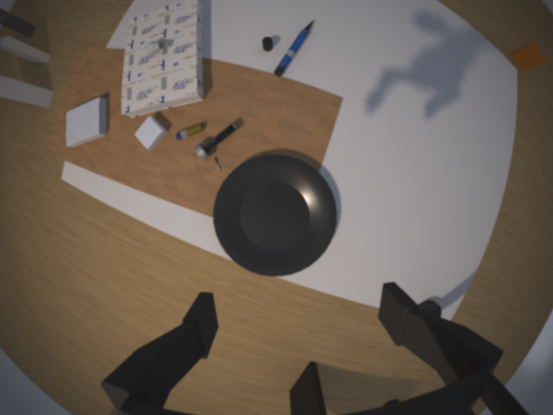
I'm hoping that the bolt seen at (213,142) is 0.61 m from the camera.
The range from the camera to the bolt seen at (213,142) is 0.376 m.
